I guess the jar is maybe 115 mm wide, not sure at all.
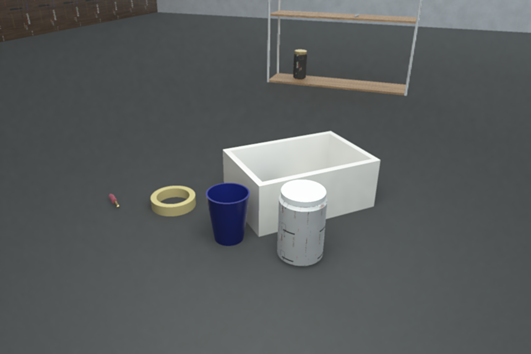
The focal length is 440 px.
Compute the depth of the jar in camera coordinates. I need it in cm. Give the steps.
True size ≈ 8.5 cm
Endpoints: (278, 222), (324, 224)
Size in the image = sqrt((324 - 278)^2 + (224 - 222)^2) = 46 px
Distance = focal length * true size / size in the image = 440 * 8.5 / 46 = 81.3 cm
